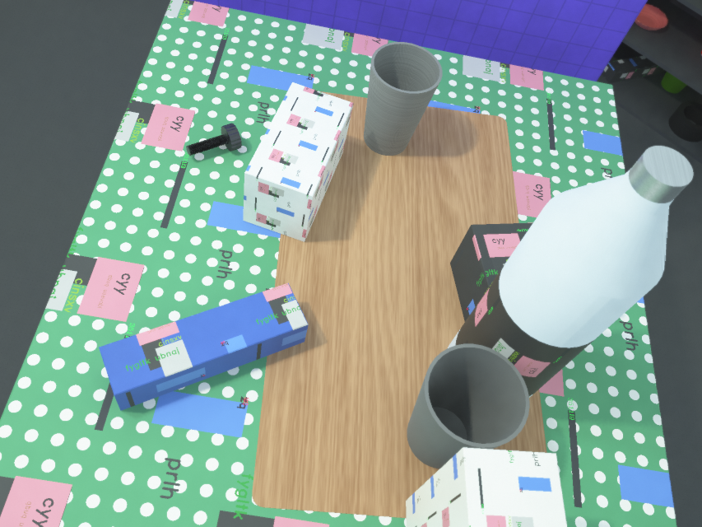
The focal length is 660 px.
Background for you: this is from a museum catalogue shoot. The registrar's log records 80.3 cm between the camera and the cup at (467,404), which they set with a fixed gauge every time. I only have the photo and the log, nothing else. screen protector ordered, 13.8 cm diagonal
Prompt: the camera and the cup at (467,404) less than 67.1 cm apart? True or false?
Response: False

